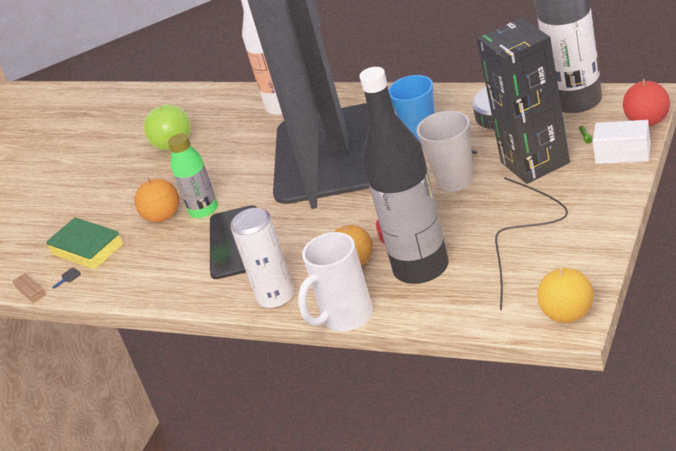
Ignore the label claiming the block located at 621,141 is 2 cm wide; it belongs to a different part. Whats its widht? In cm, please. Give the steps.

Distance from the camera: about 184.5 cm
Endpoints: (593, 143), (649, 140)
Size in pixels = sqrt((649 - 593)^2 + (143 - 140)^2) = 56 px
Focal length: about 1350 px
Real size = distance from the camera * size in pixels / focal length = 184.5 * 56 / 1350 = 7.7 cm
